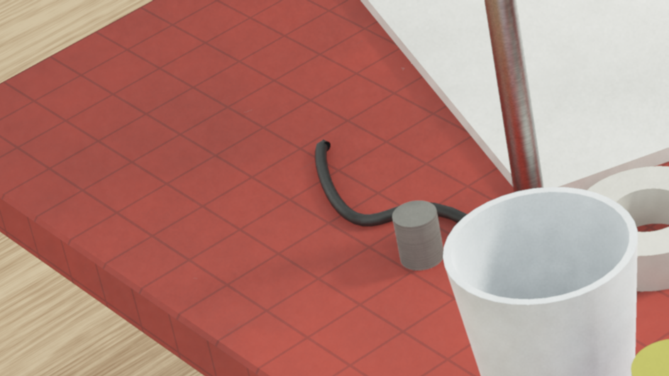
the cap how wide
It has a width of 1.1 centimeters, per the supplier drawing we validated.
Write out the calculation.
Physical size ≈ 1.1 cm (as stated)
No estimate is needed, so the answer is 1.1 cm.
